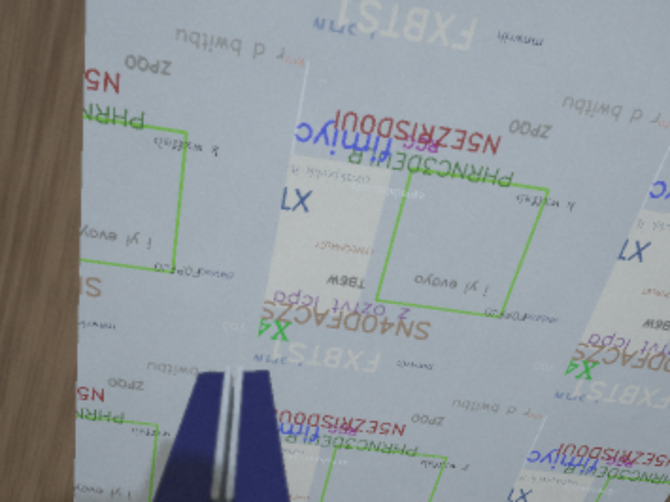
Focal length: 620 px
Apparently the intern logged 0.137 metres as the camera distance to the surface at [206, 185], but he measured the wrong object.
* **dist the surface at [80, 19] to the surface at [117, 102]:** 0.021 metres
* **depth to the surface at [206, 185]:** 0.164 metres
